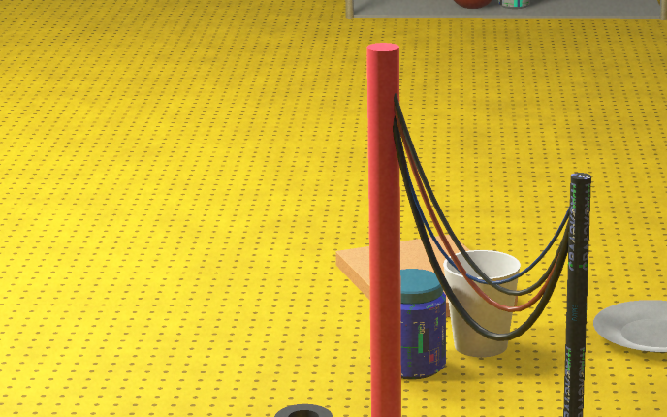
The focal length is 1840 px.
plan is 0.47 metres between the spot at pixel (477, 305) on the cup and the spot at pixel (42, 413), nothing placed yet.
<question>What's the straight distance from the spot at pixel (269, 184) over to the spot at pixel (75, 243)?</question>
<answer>approx. 0.33 metres</answer>
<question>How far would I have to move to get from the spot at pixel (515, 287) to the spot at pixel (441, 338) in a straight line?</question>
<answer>approx. 0.11 metres</answer>
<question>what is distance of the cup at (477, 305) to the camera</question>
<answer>approx. 2.04 metres</answer>
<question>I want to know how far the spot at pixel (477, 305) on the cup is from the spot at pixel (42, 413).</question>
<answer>approx. 0.49 metres</answer>
